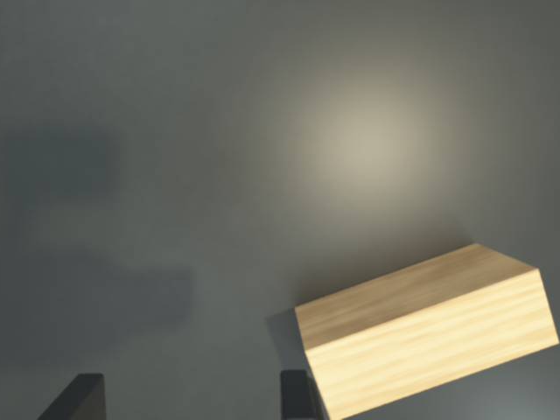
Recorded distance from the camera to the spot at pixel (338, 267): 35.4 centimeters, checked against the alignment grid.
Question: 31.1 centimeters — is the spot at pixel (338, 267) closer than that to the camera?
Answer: no

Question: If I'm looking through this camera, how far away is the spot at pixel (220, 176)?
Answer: 33.9 centimeters

